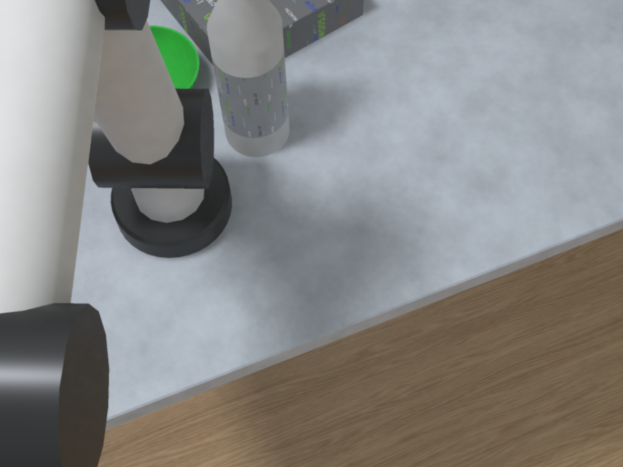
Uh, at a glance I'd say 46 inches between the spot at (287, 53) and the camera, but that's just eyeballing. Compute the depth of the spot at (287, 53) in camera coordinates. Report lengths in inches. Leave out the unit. 45.1
